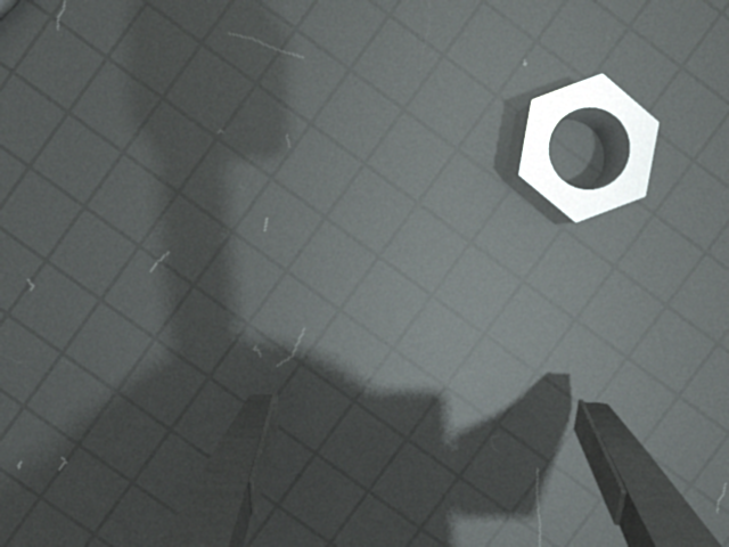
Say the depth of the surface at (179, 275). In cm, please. I'd estimate 14 centimeters.
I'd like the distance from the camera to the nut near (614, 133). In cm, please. I'd say 13 centimeters.
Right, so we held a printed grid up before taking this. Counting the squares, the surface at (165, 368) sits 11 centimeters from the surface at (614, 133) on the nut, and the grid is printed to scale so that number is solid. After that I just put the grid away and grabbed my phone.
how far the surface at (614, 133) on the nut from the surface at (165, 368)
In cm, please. 11 centimeters
